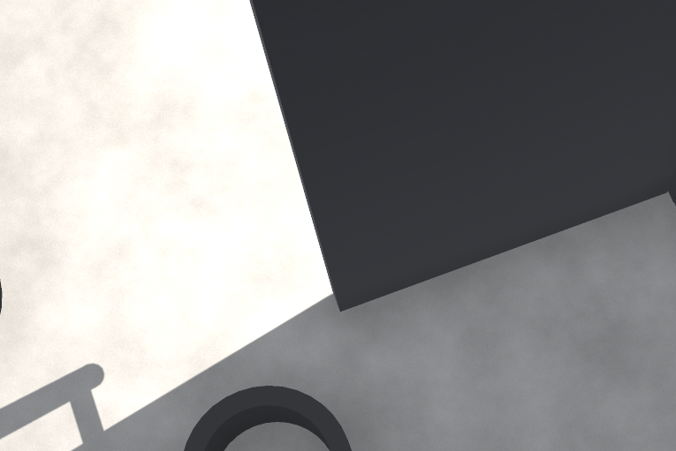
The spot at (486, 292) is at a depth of 1.053 m.
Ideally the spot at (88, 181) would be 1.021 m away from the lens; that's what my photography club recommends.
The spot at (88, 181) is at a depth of 1.096 m.
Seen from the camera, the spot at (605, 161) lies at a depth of 0.961 m.
